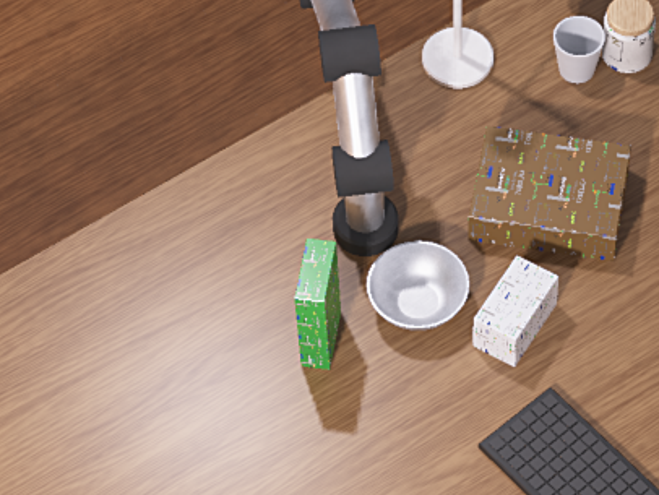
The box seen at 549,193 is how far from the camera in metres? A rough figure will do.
3.7
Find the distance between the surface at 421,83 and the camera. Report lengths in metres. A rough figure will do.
3.9
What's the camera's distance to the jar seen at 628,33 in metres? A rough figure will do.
3.8
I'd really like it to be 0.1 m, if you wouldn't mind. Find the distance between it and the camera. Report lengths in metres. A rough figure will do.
3.8
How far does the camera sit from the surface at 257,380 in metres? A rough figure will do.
3.6
